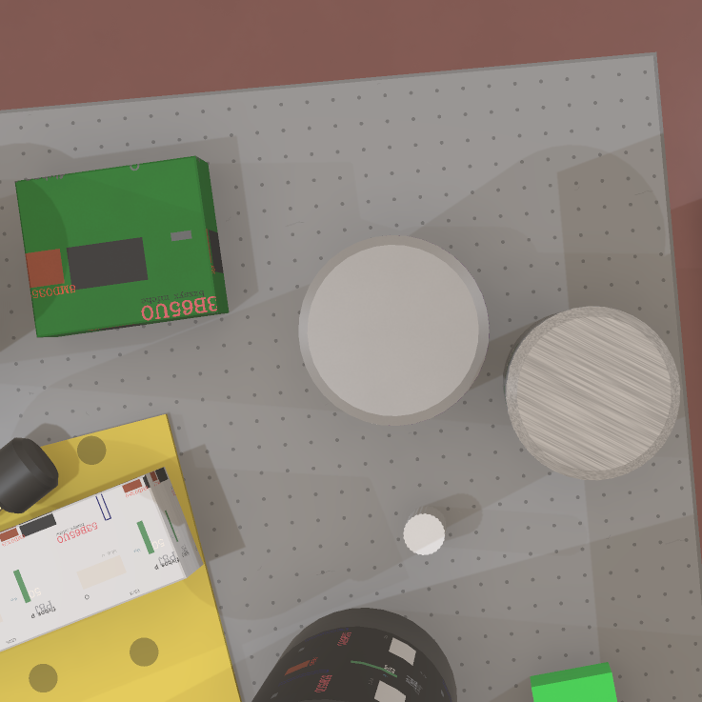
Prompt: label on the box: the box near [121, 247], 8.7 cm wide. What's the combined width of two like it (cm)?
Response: 17.4

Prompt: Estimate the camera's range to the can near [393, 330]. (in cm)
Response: 52.3

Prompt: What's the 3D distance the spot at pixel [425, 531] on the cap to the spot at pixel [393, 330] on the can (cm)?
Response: 12.6

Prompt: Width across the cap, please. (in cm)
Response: 1.8

